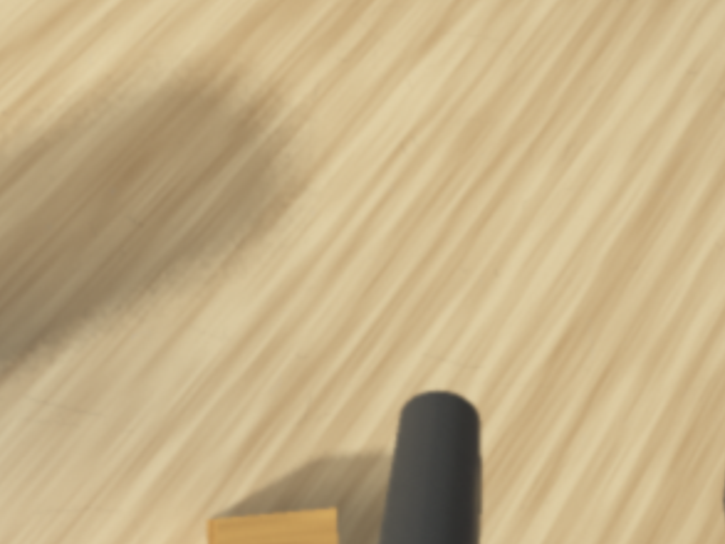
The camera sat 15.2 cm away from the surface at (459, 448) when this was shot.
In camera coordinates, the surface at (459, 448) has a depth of 15.2 cm.
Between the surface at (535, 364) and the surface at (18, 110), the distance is 21.7 cm.
